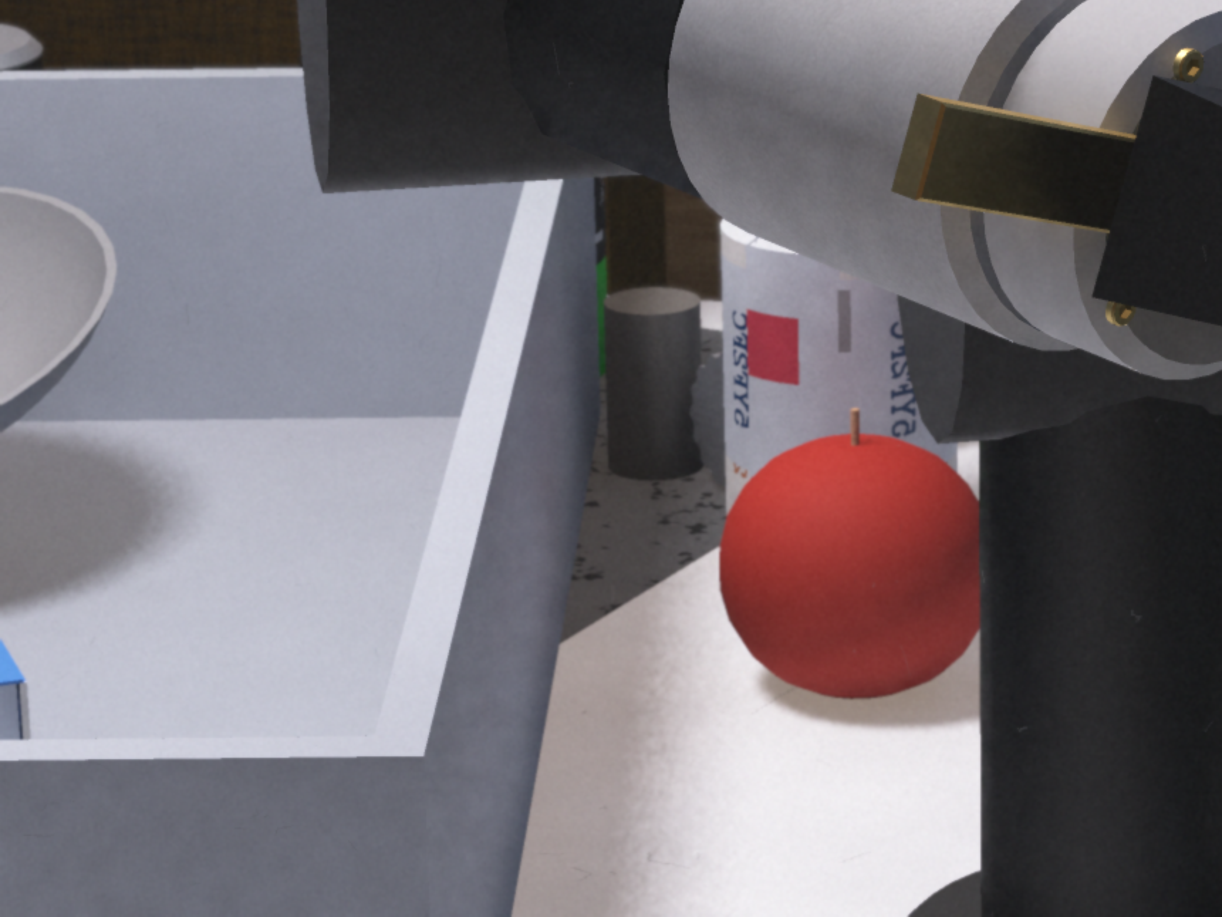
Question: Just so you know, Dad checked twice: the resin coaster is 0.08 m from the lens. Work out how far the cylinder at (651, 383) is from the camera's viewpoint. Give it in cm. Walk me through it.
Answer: Real span ≈ 2.8 cm
Edge pixels: (606, 384), (694, 383)
Apparent span = sqrt((694 - 606)^2 + (384 - 383)^2) = 88 px
Focal length ≈ 4590 px
Distance from the camera = focal length * real span / apparent span = 4590 * 2.8 / 88 = 146.0 cm
